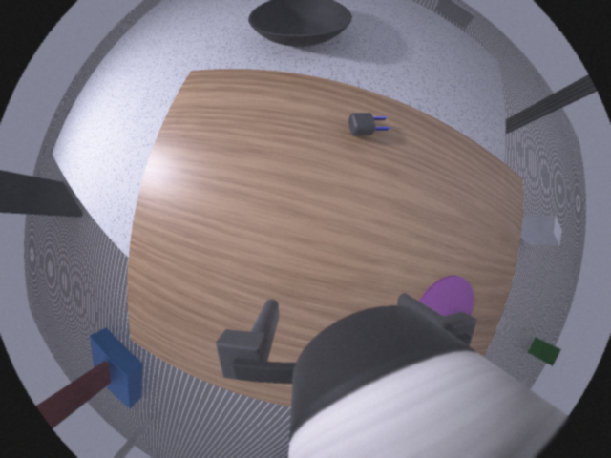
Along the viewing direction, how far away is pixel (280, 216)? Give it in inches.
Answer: 7.7
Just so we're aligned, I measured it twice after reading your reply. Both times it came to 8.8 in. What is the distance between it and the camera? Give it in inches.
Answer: 8.8
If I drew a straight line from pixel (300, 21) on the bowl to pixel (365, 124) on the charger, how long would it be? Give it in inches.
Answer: 10.4
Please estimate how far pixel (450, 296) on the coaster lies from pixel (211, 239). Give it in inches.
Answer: 12.8
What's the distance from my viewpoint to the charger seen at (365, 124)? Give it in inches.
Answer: 7.9
